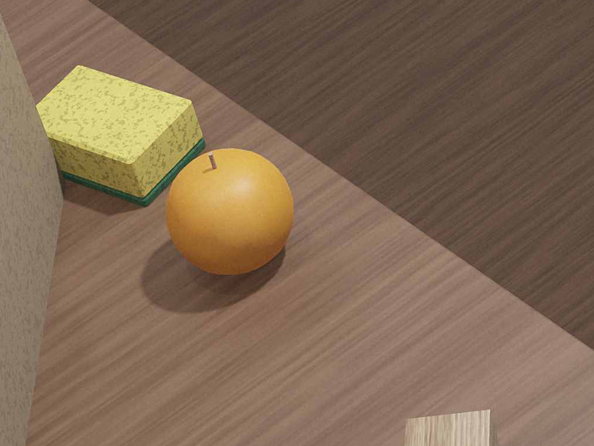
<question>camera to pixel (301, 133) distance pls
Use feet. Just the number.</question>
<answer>9.6</answer>
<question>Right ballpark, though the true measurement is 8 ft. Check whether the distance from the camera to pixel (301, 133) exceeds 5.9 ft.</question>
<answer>yes</answer>
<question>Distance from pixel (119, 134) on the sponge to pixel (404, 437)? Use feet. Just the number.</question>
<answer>0.8</answer>
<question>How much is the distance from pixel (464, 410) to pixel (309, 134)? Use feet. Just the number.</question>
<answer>4.1</answer>
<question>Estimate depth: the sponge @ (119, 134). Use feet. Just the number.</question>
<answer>4.4</answer>
